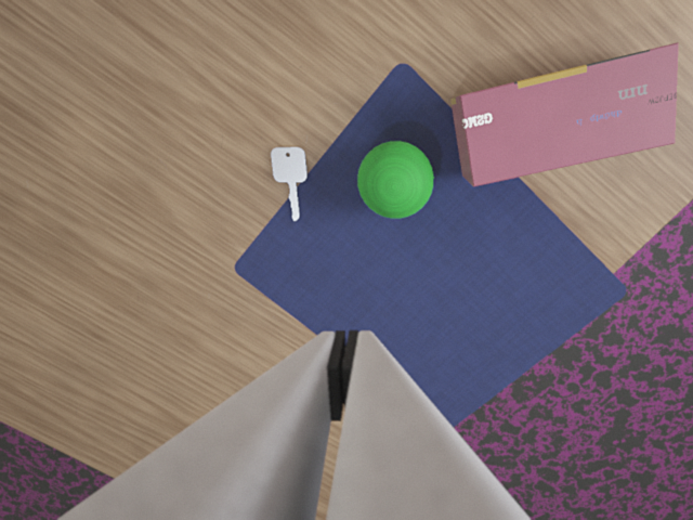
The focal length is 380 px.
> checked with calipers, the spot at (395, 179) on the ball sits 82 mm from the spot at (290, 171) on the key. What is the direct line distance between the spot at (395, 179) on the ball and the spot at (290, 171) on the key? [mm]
Straight line: 82 mm.
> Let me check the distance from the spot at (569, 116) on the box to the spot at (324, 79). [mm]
It comes to 141 mm.
